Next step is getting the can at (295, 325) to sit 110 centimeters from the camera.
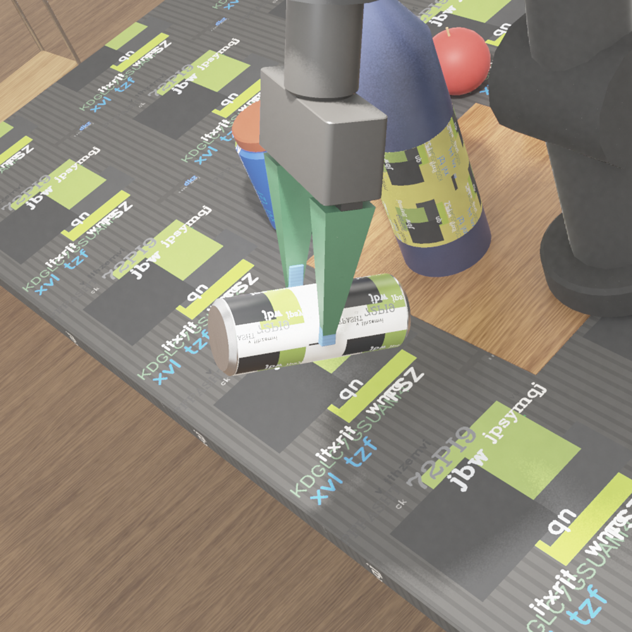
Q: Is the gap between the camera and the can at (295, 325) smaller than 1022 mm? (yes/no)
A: Yes.
